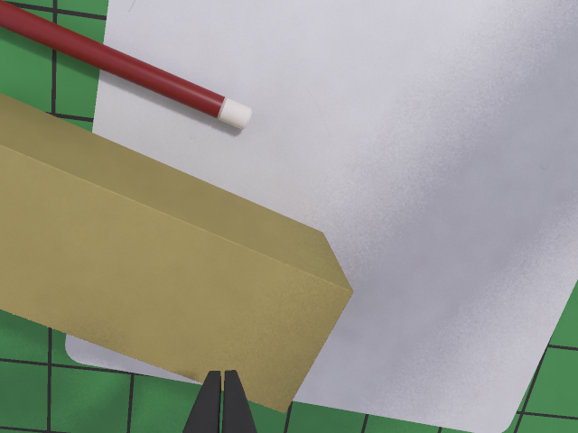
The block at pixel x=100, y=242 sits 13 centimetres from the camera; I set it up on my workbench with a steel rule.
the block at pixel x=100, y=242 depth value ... 13 centimetres
